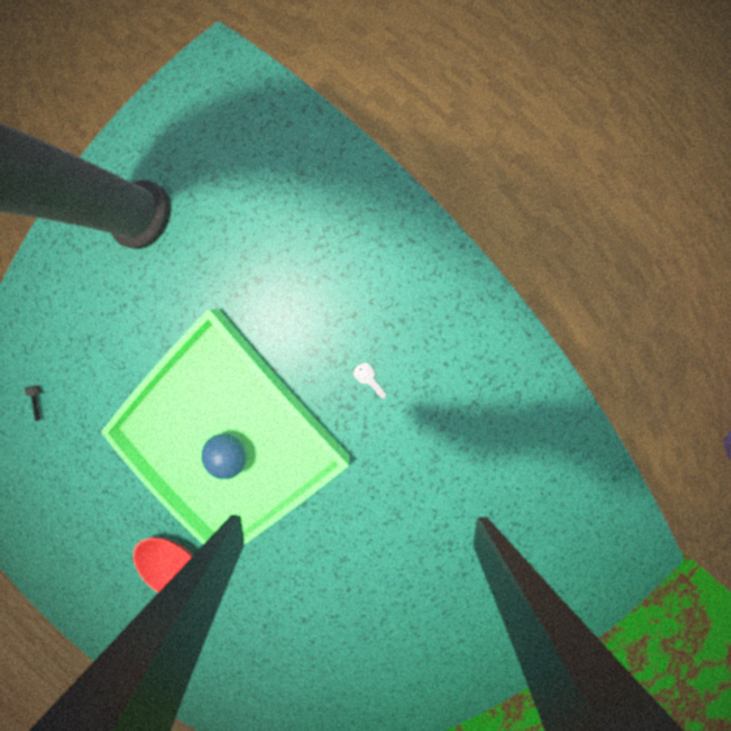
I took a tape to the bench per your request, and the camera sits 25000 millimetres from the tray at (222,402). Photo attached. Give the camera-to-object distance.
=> 25000 millimetres can't be right. It looks like about 444 millimetres.
